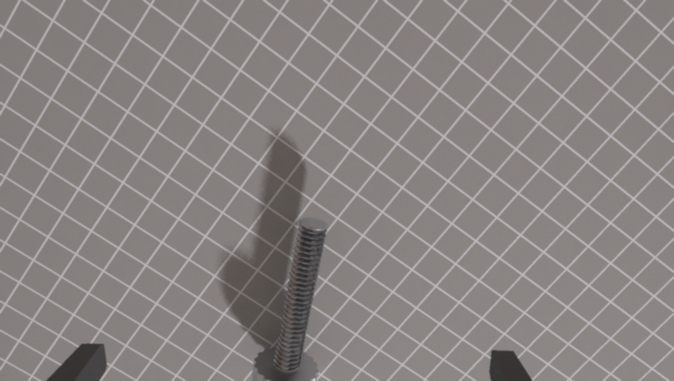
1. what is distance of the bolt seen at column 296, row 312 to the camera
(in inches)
Around 6.3in
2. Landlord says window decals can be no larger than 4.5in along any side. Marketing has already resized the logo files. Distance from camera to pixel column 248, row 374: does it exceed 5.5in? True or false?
True
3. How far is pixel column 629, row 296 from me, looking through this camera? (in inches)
Around 6.8in
